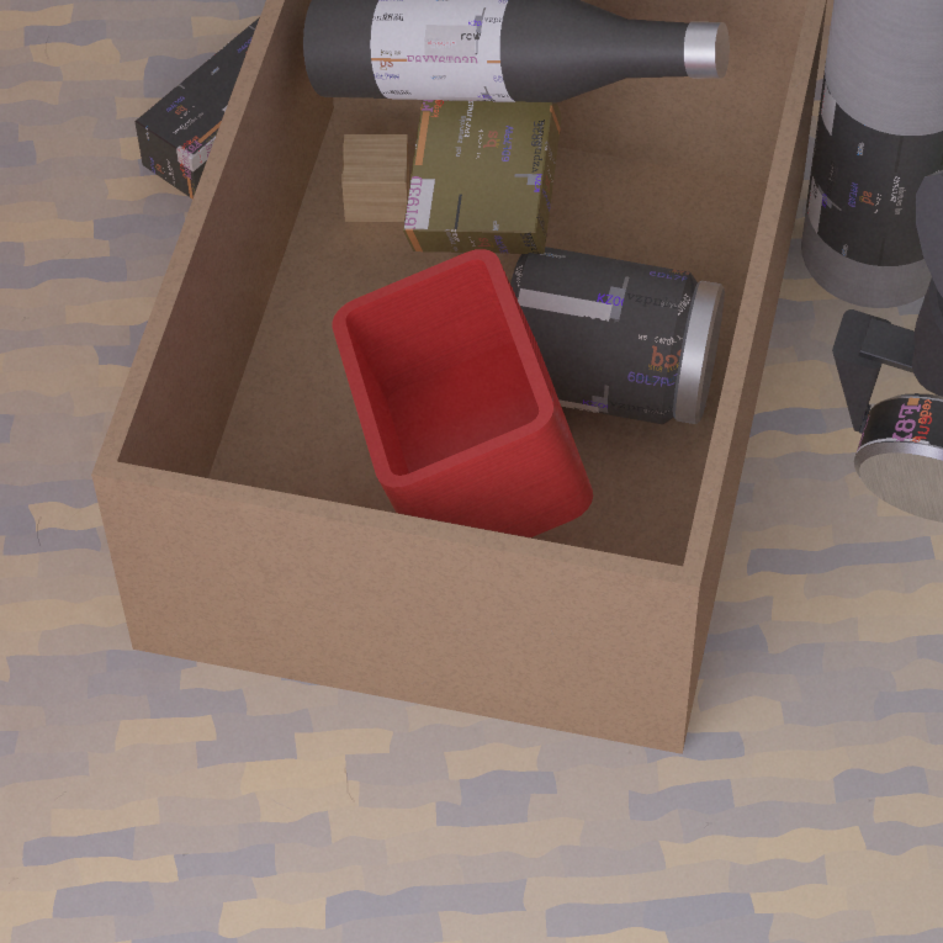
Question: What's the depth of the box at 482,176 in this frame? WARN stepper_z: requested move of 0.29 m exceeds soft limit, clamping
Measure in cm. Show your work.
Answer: Real size ≈ 7.9 cm
Edge pixels: (412, 167), (553, 185)
Apparent size = sqrt((553 - 412)^2 + (185 - 167)^2) = 142 px
Focal length ≈ 2760 px
Distance from the camera = focal length * real size / apparent size = 2760 * 7.9 / 142 = 153.5 cm
